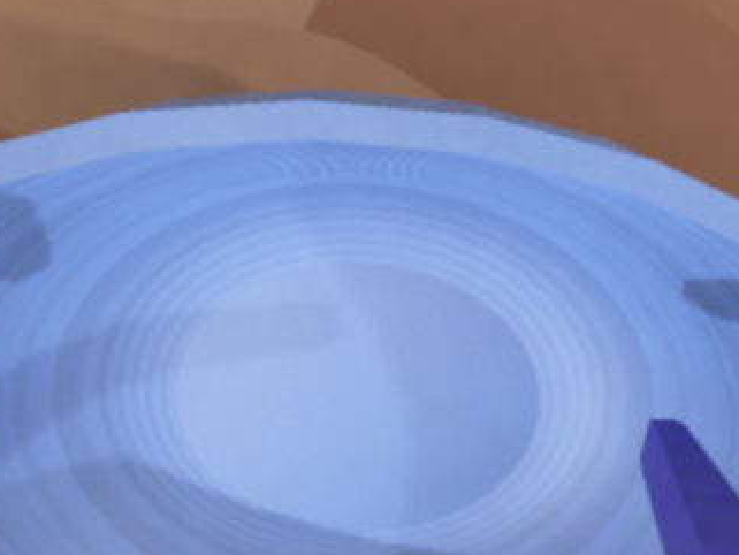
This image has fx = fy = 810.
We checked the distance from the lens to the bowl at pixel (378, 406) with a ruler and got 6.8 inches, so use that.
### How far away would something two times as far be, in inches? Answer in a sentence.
That would be 13.6 inches.

